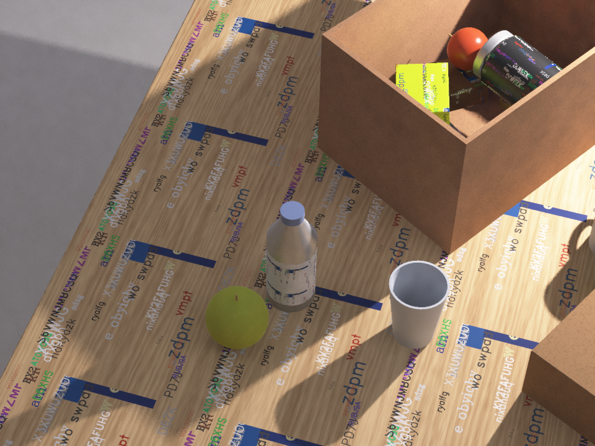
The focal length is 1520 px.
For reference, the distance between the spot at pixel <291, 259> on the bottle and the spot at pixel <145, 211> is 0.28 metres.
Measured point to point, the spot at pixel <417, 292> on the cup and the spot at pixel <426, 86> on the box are 0.3 metres apart.
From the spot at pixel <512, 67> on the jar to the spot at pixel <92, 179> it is 1.24 metres.
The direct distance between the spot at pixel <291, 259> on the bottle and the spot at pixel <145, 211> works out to 0.28 metres.
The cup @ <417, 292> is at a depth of 1.92 metres.
